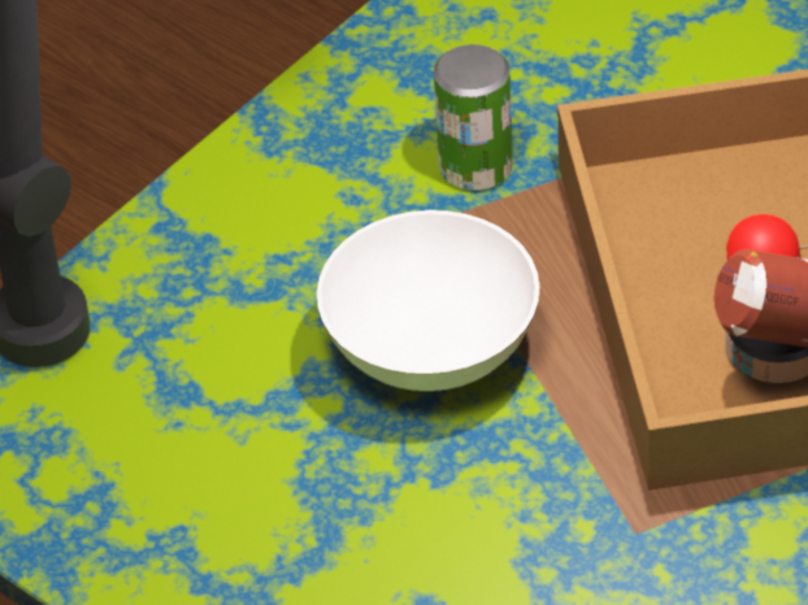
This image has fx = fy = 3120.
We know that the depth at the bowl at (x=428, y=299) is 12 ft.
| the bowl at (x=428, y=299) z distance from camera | 12 ft |
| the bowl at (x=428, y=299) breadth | 0.8 ft |
